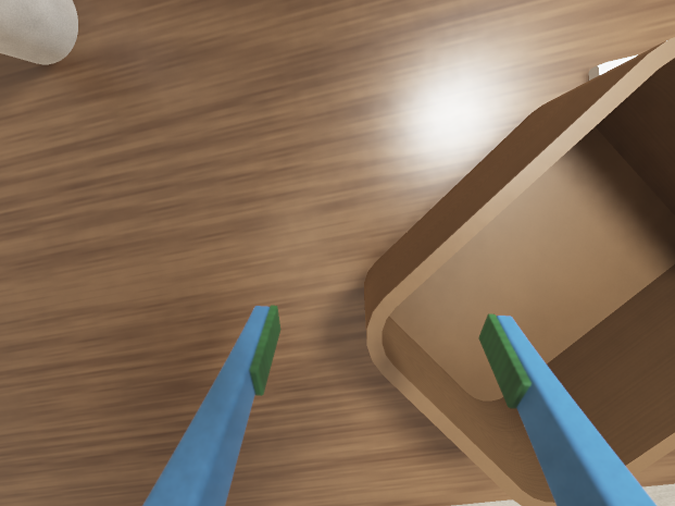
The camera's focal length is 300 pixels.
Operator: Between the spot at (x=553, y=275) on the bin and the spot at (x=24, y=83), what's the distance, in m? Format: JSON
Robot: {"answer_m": 0.395}
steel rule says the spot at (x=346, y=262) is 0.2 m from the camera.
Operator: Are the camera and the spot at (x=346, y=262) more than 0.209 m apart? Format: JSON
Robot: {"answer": false}
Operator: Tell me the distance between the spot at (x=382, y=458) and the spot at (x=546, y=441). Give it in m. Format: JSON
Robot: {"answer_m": 0.202}
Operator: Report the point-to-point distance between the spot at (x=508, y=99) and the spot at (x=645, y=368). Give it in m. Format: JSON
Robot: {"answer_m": 0.161}
